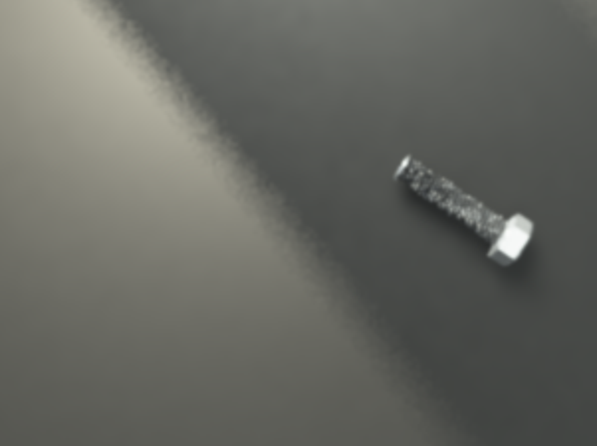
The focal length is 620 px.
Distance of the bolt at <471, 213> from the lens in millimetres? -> 164mm
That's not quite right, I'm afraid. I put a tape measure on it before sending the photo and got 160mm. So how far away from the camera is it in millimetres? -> 160mm
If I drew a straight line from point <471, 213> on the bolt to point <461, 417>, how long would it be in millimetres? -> 61mm
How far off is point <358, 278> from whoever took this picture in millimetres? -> 177mm
